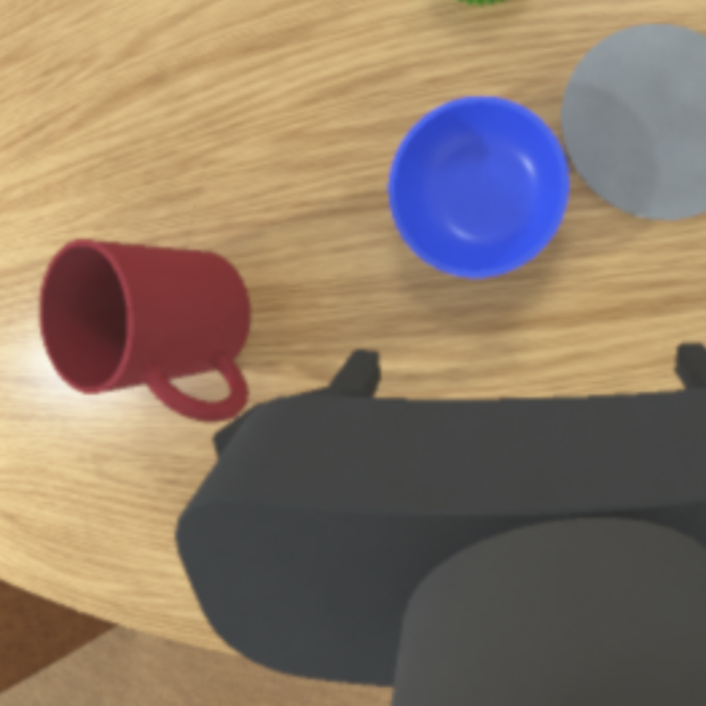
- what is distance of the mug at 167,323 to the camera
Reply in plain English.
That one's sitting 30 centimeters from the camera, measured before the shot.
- It's 30 centimeters, as stated.
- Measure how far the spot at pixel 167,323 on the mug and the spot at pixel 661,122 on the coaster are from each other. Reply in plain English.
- Straight line: 28.2 centimeters.
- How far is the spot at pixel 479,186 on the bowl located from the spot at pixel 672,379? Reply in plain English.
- I get 14.9 centimeters.
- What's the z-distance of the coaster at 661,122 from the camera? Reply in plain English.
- 25.7 centimeters.
